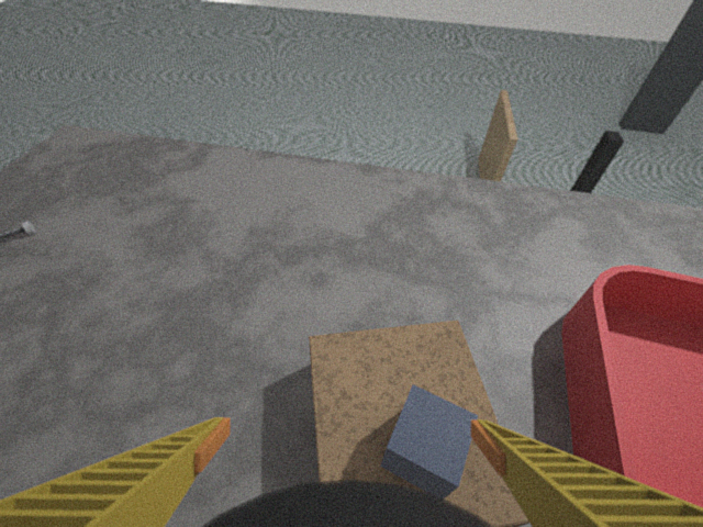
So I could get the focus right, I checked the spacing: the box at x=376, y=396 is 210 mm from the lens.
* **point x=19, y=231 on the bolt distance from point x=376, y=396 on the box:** 355 mm.
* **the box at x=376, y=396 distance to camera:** 210 mm.
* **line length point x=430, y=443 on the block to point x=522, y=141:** 2493 mm.
